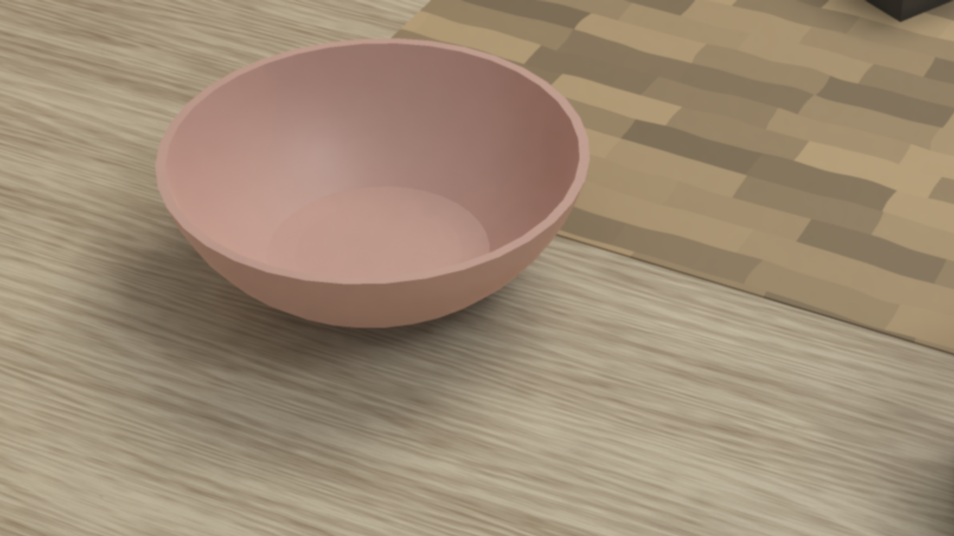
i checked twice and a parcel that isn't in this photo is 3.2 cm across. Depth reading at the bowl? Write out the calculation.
True span: about 12.5 cm
Edges: (158, 188), (584, 177)
Span in pixels = sqrt((584 - 158)^2 + (188 - 177)^2) = 426 px
Focal length: about 2230 px
Depth = focal length * true span / span in pixels = 2230 * 12.5 / 426 = 65.4 cm
